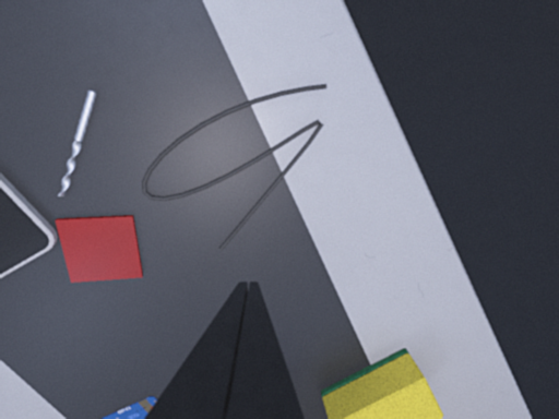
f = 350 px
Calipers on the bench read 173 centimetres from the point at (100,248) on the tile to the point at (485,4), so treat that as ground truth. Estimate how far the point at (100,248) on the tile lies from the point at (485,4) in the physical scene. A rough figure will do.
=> 173 centimetres
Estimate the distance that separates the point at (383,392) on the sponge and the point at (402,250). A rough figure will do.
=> 16 centimetres
